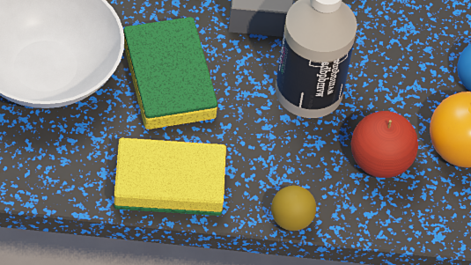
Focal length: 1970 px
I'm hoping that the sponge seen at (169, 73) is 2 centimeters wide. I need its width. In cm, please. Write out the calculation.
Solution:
Distance ≈ 193.9 cm
Edge pixels: (133, 82), (205, 63)
Size in the image = √((205 − 133)² + (82 − 63)²) = 74 px
Real size = distance × size in the image ÷ focal length = 193.9 × 74 ÷ 1970 = 7.3 cm
